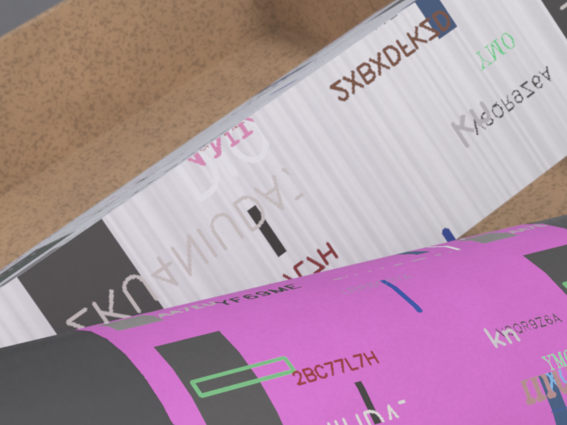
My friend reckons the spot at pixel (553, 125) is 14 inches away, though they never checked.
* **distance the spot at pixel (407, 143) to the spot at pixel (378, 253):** 1.3 inches
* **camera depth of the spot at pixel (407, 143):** 17 inches
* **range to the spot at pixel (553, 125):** 17.6 inches
